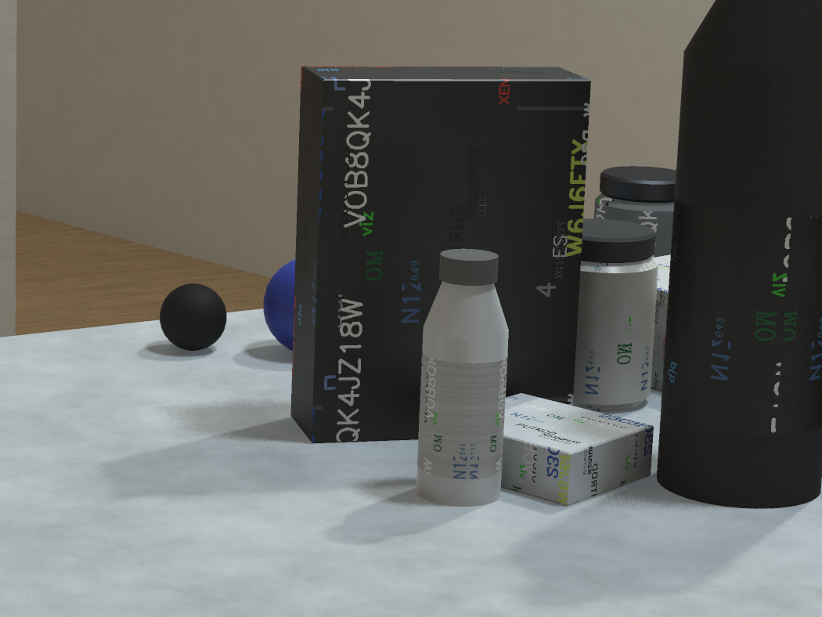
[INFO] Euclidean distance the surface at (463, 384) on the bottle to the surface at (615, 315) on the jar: 211 millimeters.
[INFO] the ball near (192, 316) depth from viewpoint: 1484 millimeters.
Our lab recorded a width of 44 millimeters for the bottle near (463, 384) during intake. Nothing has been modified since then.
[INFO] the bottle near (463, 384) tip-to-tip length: 135 millimeters.
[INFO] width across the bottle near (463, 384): 44 millimeters.
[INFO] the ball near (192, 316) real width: 42 millimeters.
